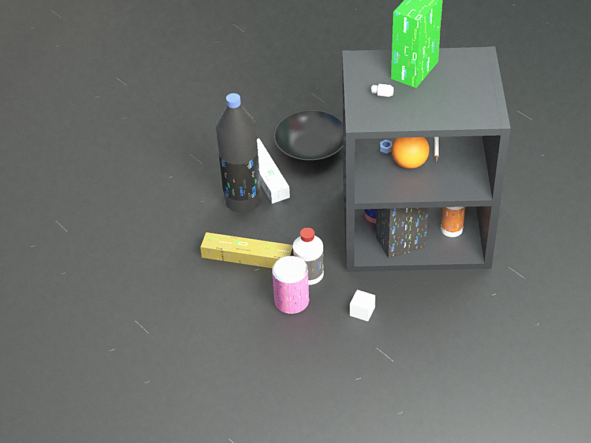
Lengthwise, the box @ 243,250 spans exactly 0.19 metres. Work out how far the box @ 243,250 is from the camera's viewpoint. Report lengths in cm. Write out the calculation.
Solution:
True size = 19.0 cm (from the question)
Edges: (201, 244), (284, 256)
Apparent size = √((284 − 201)² + (256 − 244)²) = 84 px
Focal length ≈ 1160 px
Distance = focal length × true size ÷ apparent size = 1160 × 19.0 ÷ 84 = 262.4 cm
